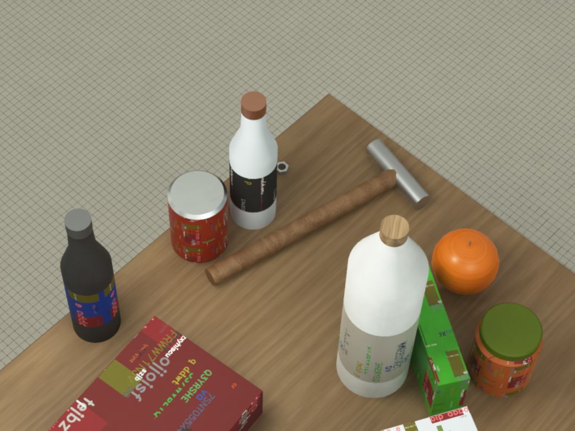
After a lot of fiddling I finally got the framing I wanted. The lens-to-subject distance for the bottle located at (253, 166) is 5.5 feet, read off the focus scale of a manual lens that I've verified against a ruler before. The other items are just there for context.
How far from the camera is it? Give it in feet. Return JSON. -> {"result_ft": 5.5}
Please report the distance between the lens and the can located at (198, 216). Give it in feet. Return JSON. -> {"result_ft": 5.5}
